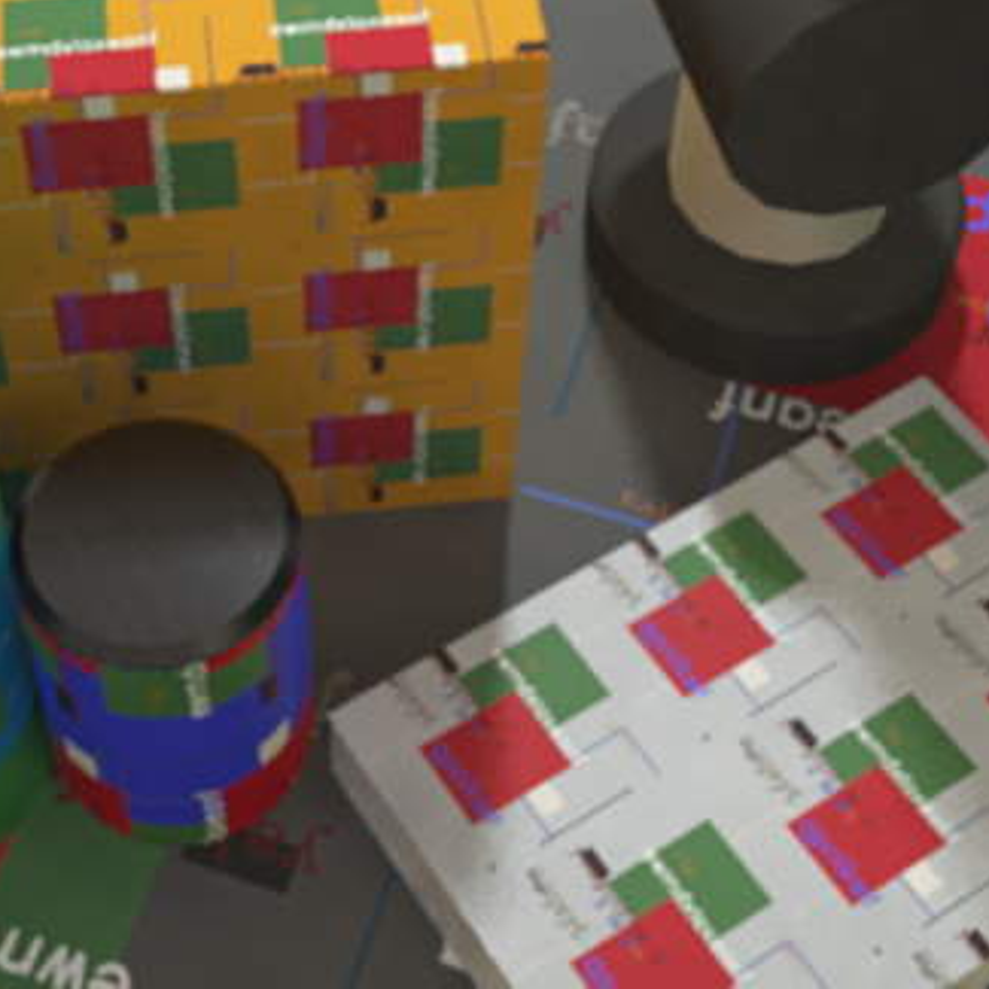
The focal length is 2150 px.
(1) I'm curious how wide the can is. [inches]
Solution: 2.8
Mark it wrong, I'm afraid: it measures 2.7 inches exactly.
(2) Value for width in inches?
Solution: 2.7
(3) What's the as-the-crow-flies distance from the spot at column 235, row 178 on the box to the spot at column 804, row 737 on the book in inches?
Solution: 8.4
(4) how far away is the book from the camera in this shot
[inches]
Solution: 22.5
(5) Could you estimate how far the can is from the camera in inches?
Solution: 20
